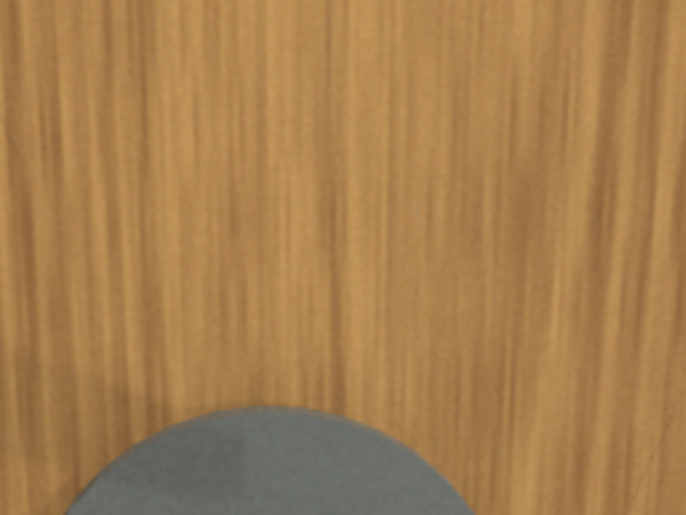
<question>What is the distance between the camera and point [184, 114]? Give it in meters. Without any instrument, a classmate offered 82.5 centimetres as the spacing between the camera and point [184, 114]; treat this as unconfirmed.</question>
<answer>0.168 m</answer>
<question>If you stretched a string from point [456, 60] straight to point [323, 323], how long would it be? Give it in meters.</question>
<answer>0.047 m</answer>
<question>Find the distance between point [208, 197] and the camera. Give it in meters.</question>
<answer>0.171 m</answer>
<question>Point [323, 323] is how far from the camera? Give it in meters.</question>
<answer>0.178 m</answer>
